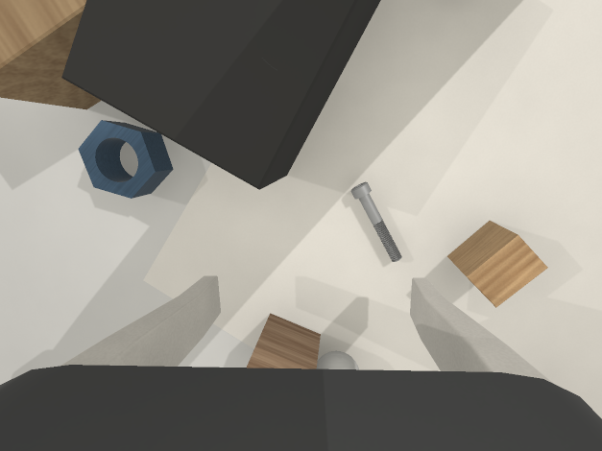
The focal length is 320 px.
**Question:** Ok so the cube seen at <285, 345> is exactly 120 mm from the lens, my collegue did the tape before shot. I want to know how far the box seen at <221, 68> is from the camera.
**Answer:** roughly 75 mm

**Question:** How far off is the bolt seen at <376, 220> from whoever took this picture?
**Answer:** roughly 115 mm

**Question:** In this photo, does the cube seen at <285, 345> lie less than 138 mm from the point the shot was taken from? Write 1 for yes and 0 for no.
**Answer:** 1

